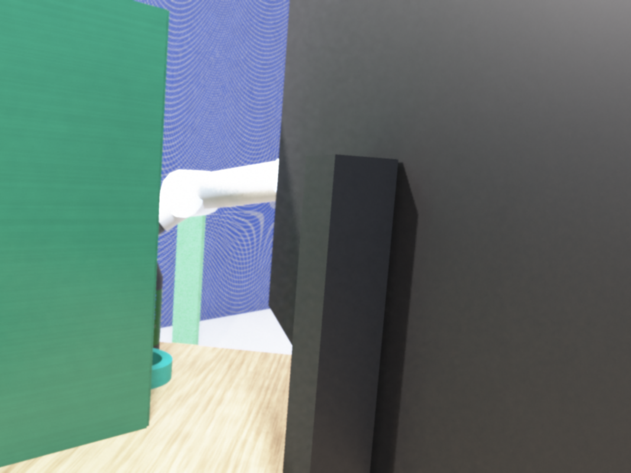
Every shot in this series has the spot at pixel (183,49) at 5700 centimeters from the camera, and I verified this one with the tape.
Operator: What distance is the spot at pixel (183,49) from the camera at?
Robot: 5700 centimeters can't be right. It looks like about 379.5 centimeters.
